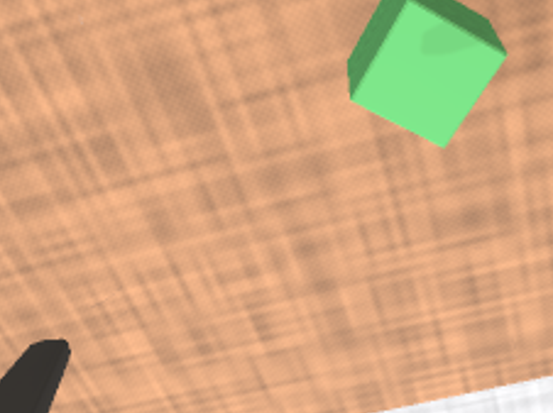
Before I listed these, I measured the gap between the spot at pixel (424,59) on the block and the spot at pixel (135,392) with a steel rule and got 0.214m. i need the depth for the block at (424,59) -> roughly 0.229m
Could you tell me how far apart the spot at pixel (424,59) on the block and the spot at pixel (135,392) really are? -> 0.214m
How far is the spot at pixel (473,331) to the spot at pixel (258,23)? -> roughly 0.163m
